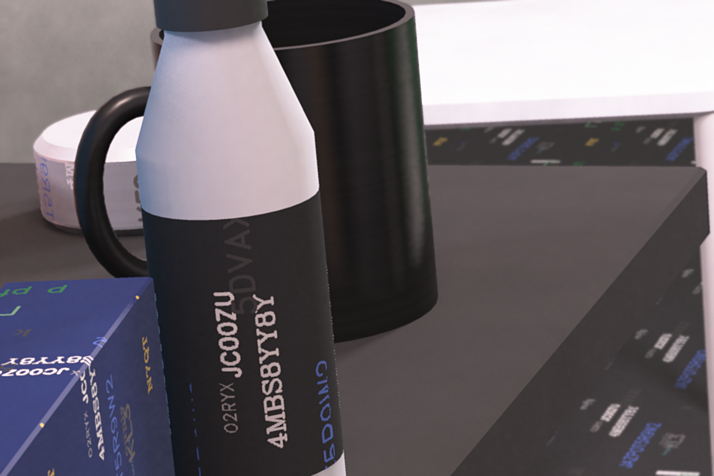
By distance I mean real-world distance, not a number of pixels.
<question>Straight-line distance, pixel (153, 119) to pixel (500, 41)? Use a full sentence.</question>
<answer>Measured in 3D, the distance from pixel (153, 119) to pixel (500, 41) is 184.6 centimetres.</answer>
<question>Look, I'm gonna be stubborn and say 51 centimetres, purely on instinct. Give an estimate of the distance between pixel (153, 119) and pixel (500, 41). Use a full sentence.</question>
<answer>The straight-line distance between pixel (153, 119) and pixel (500, 41) is 184.6 centimetres.</answer>
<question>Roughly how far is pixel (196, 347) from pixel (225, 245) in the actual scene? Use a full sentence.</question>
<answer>The Euclidean distance from pixel (196, 347) to pixel (225, 245) measures 3 centimetres.</answer>
